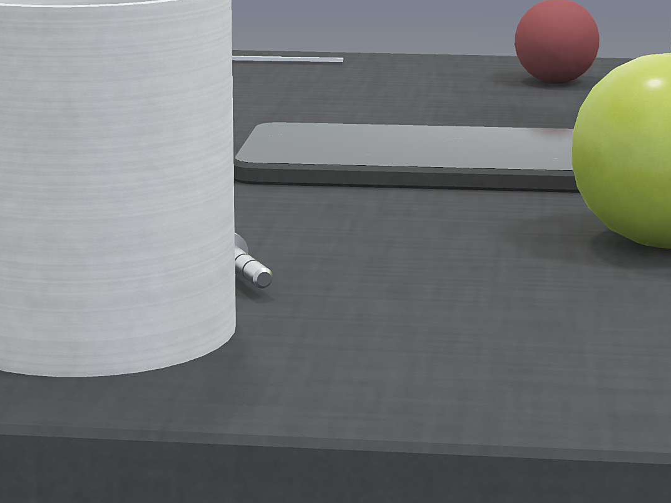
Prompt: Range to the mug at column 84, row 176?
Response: around 47 cm

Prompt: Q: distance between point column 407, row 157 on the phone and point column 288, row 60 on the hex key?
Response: around 24.6 cm

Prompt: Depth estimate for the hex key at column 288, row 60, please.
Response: around 92.6 cm

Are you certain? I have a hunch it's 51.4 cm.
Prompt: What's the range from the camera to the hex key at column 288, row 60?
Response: around 92.6 cm

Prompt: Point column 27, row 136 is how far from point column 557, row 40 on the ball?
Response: around 43.3 cm

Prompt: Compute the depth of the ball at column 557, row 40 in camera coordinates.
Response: around 85.5 cm

